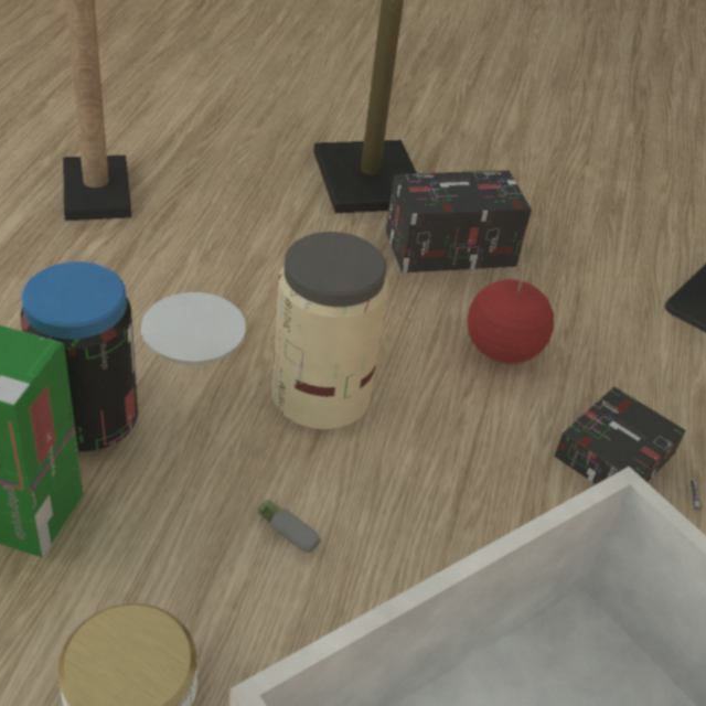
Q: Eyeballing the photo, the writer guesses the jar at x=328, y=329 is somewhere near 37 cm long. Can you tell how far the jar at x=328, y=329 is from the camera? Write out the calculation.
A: Real size ≈ 15.9 cm
Edges: (323, 429), (336, 231)
Apparent size = √((336 - 323)² + (429 - 231)²) = 198 px
Focal length ≈ 1000 px
Distance from the camera = focal length · real size / apparent size = 1000 · 15.9 / 198 = 80.3 cm
